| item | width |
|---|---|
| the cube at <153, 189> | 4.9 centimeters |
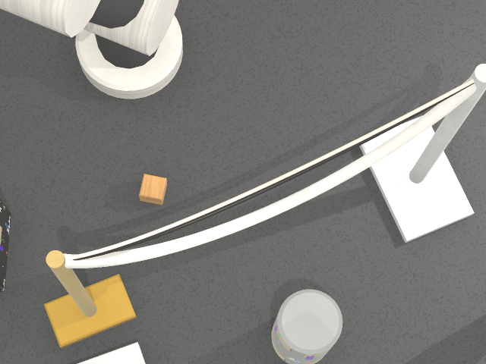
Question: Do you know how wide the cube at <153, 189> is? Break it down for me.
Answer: Real size = 4.9 cm (given)
No estimate is needed, so the answer is 4.9 cm.
